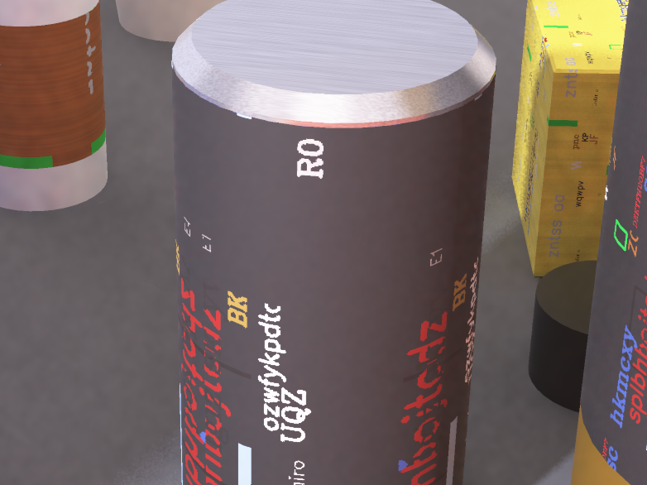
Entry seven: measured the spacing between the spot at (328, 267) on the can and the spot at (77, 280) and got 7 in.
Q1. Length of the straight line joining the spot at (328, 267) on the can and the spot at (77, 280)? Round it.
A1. 7 in.

